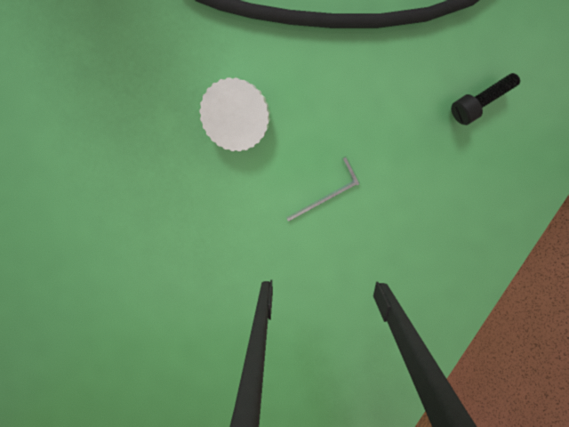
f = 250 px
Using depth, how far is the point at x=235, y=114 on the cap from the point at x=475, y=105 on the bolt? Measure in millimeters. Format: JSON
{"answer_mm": 130}

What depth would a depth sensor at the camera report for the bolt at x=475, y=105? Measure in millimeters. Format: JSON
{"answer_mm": 134}

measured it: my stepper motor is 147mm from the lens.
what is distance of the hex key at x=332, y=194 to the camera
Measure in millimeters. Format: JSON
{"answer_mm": 168}

